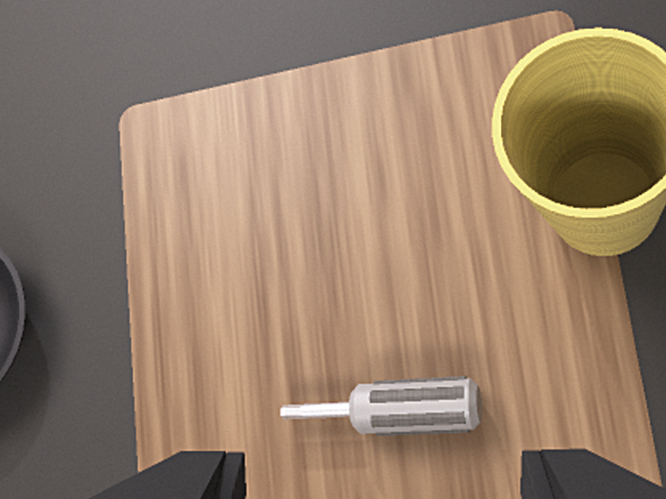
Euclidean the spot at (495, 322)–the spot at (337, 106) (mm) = 131
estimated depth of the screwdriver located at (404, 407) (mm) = 427
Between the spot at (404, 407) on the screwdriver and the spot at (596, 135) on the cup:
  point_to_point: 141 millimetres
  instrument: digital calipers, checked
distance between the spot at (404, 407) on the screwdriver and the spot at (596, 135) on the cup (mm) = 141
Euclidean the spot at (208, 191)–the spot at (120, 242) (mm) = 51
